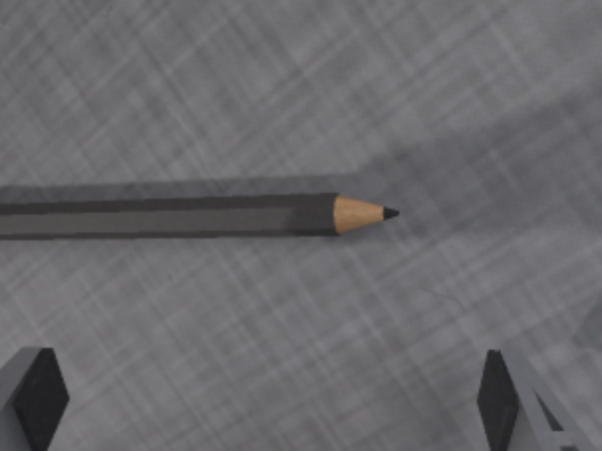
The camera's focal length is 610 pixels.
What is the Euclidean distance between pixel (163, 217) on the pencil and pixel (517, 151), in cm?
8.6 cm

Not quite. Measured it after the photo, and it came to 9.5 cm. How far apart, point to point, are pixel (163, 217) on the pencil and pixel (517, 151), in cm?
9.5 cm

